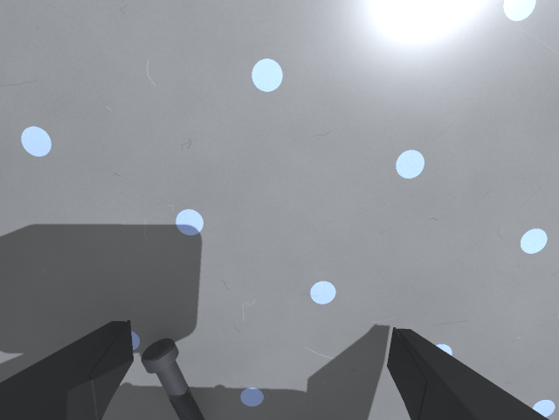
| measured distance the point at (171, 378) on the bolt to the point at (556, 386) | 15.5 cm |
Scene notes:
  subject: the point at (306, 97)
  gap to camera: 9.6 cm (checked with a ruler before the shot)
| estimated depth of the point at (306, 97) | 9.6 cm |
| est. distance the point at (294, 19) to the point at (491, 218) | 9.1 cm |
